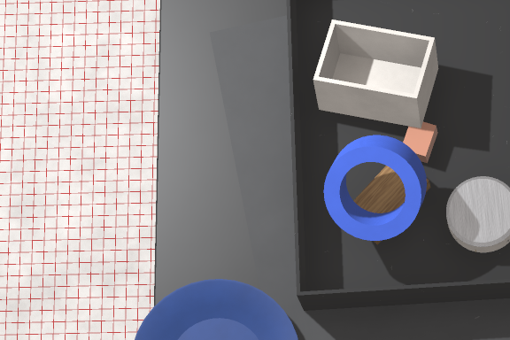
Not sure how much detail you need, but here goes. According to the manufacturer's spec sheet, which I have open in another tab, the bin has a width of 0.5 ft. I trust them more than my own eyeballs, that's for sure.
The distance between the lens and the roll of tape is 12.3 ft.
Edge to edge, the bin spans 0.5 ft.
